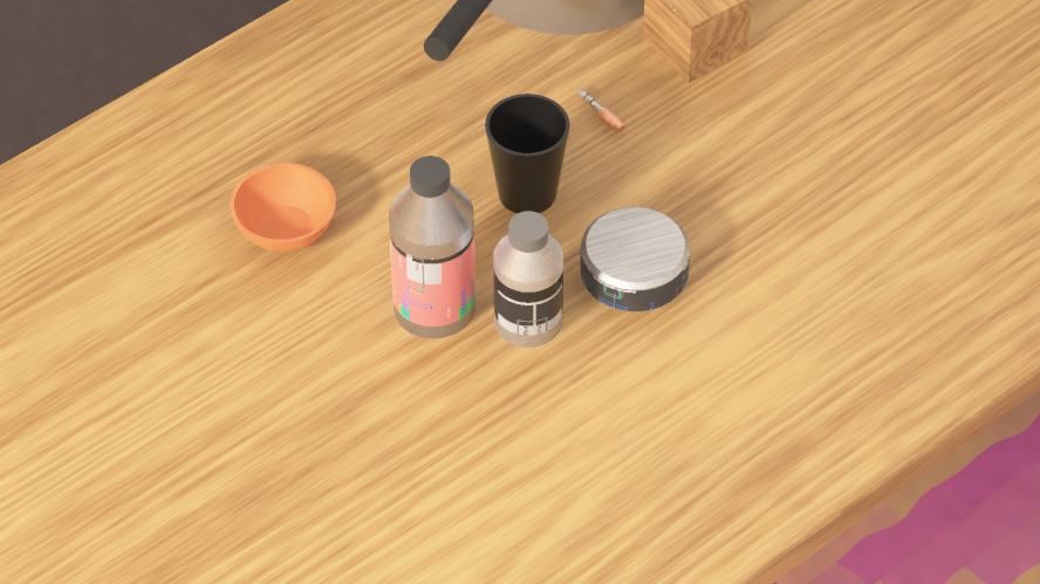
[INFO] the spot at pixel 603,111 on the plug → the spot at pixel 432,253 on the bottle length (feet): 0.9
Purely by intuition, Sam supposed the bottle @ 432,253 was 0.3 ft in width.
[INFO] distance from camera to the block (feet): 8.9
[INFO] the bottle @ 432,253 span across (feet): 0.2
